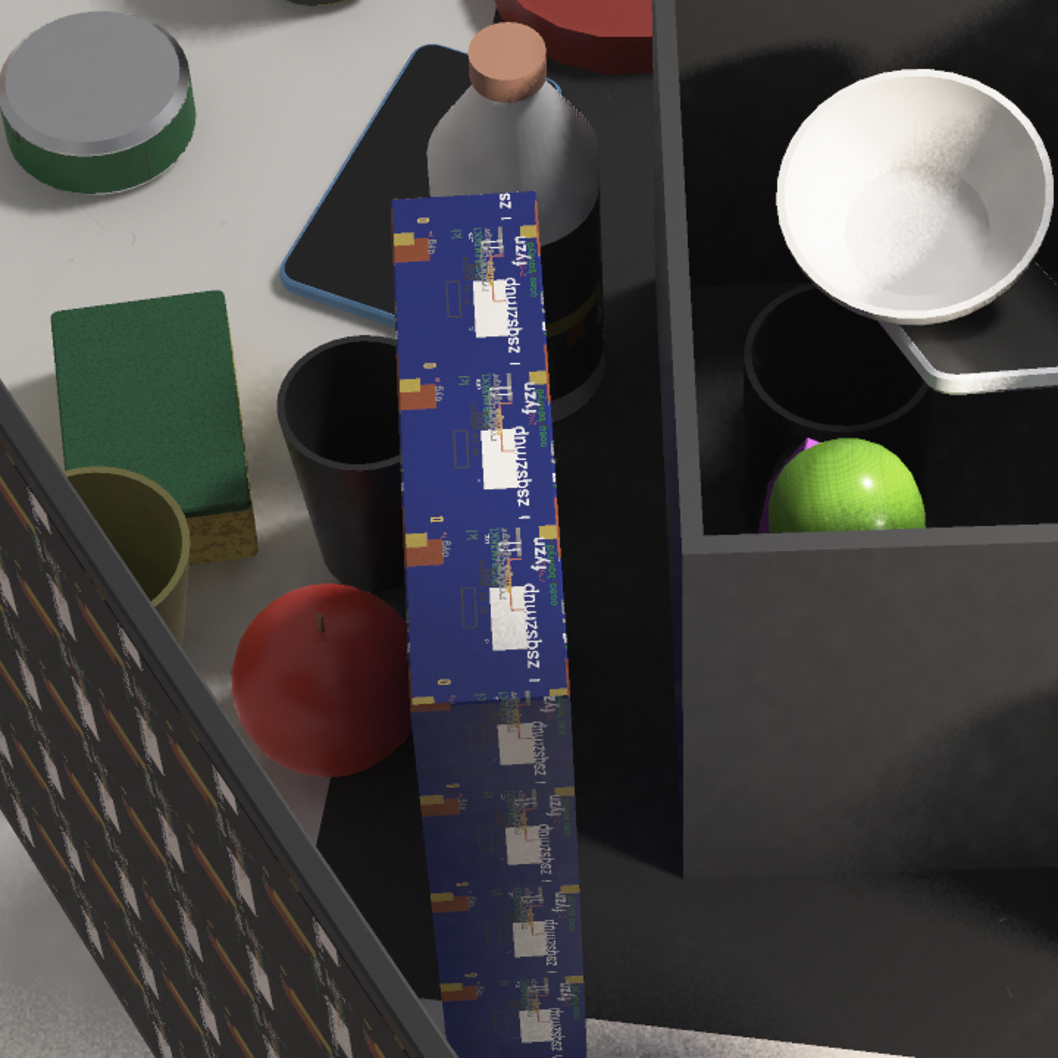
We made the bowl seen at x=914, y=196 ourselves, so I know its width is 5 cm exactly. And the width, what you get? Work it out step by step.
Physical size = 5.0 cm, as given
Answer: 5.0 cm
